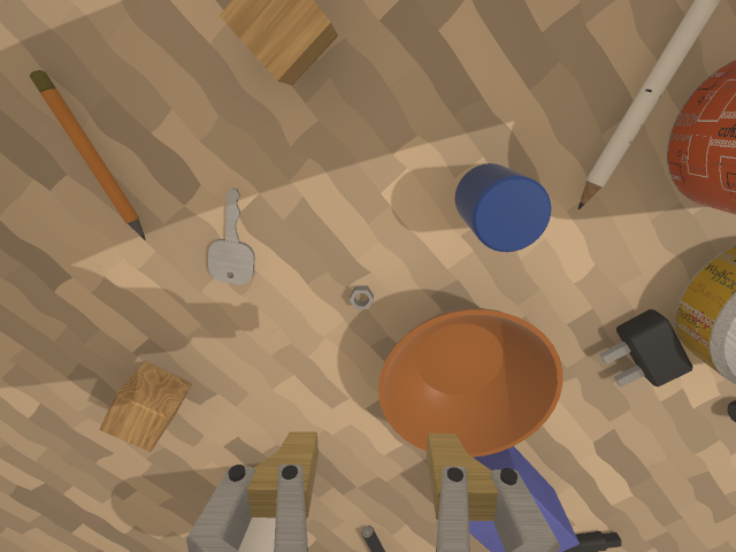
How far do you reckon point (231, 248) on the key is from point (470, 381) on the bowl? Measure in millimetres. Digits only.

173

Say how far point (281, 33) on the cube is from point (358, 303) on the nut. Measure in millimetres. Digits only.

143

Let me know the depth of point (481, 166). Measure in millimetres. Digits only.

204

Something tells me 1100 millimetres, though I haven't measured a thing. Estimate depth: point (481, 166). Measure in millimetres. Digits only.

204

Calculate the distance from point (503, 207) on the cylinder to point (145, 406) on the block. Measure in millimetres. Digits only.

232

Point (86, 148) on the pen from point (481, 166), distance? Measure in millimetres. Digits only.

206

